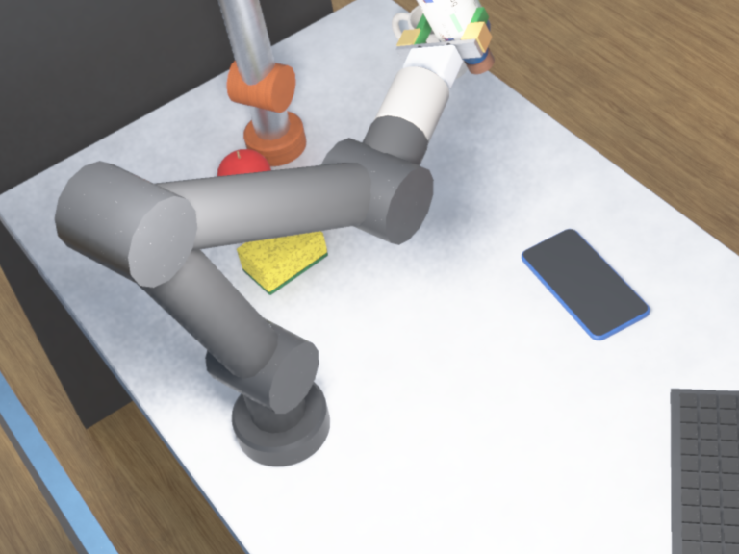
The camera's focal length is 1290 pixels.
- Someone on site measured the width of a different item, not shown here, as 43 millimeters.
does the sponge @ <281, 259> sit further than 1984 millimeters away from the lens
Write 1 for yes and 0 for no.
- 0
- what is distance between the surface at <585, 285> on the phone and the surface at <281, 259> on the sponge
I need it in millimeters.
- ~346 millimeters
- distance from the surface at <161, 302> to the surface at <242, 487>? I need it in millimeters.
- ~307 millimeters
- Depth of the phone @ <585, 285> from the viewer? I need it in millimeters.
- ~1446 millimeters
